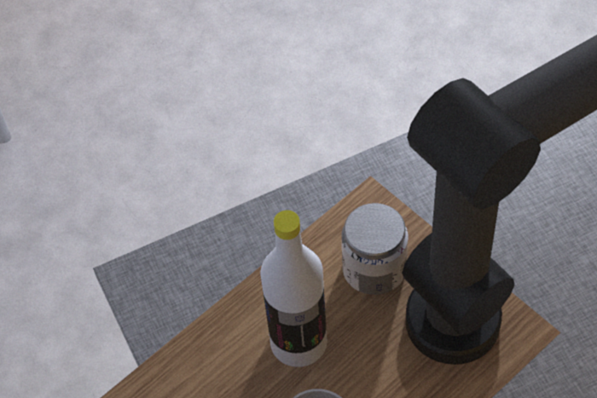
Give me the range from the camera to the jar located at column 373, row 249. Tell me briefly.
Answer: 1.64 metres from the camera.
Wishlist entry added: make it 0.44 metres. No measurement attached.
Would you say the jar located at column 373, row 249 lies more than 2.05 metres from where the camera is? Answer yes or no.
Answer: no
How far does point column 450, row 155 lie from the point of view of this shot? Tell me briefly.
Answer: Somewhere near 1.31 metres.
